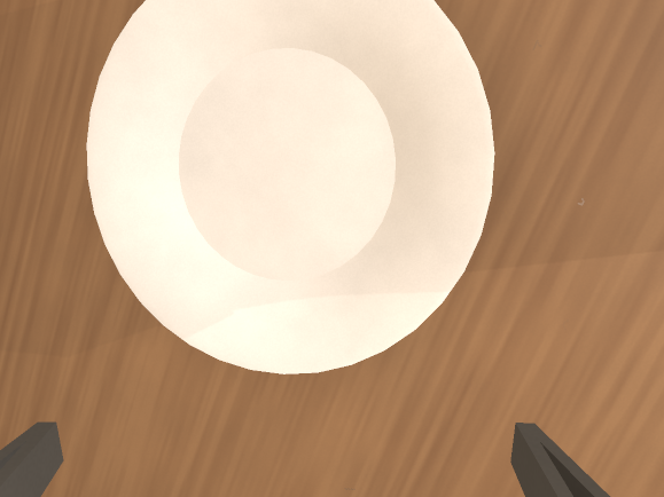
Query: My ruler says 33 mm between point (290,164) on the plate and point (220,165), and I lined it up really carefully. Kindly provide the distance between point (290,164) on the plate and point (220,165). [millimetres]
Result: 33
